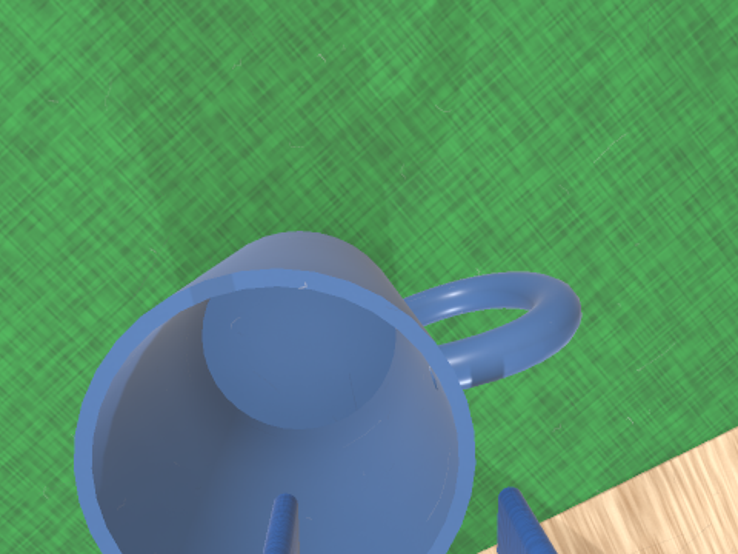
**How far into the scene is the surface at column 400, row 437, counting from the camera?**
144 millimetres

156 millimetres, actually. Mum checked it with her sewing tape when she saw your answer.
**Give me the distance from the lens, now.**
156 millimetres

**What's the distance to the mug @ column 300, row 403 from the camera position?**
201 millimetres

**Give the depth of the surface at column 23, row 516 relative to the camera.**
203 millimetres

